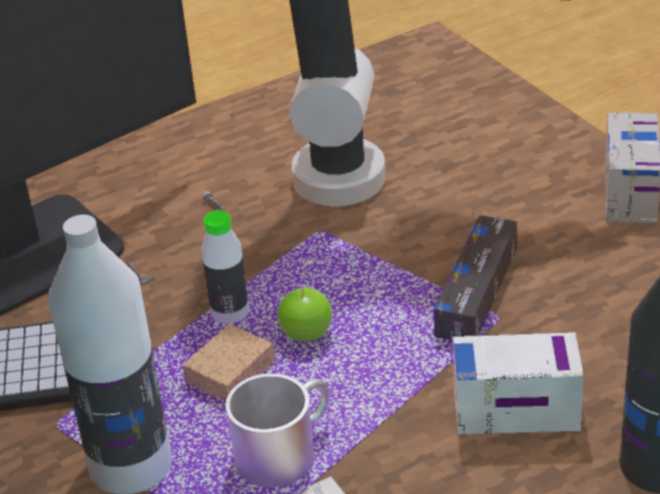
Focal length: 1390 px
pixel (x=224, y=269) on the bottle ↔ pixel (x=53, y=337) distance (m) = 0.22
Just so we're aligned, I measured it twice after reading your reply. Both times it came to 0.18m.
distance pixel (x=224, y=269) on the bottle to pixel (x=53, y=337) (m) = 0.18
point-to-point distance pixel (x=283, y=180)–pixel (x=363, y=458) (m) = 0.43
